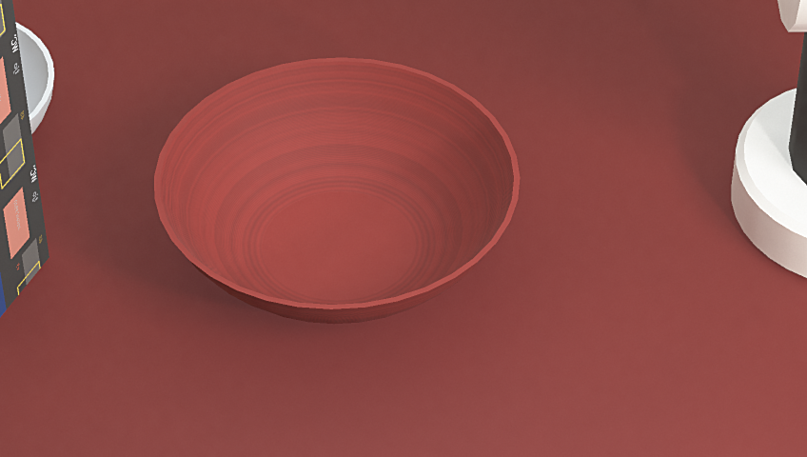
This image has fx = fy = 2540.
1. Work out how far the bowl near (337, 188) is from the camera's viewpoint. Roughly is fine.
Roughly 1.3 metres.
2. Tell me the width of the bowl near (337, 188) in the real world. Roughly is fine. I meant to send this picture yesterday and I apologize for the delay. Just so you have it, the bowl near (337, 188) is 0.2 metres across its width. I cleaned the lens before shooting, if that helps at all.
0.2 metres
